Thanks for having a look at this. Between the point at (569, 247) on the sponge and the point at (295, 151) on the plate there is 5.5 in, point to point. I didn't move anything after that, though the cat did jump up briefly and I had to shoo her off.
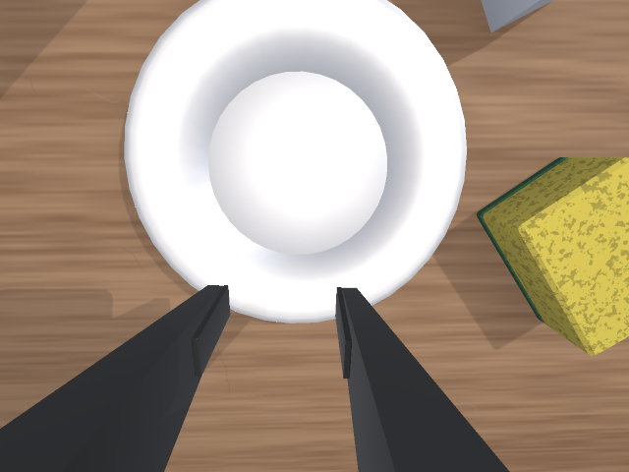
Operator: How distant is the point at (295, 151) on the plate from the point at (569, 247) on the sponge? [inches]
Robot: It comes to 5.5 in.
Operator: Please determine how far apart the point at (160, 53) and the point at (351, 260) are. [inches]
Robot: 5.4 in
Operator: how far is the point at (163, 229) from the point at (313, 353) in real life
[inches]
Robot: I get 4.6 in.
